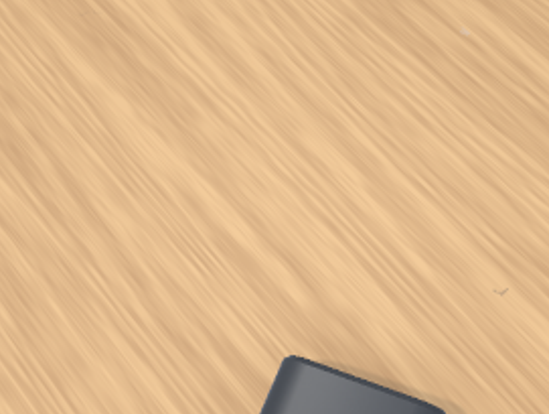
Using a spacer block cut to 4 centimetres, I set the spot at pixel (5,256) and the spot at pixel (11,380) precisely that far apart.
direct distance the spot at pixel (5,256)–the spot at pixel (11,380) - 4 centimetres
